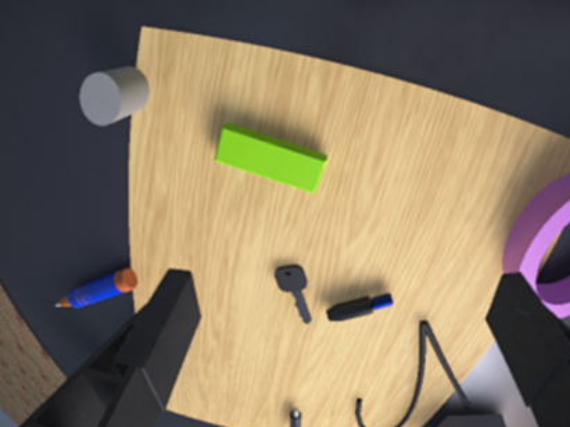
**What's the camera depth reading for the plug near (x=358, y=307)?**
about 21.1 cm

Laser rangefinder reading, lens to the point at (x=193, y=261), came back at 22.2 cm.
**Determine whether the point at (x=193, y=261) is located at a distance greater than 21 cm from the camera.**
yes

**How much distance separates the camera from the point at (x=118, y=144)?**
about 19.1 cm

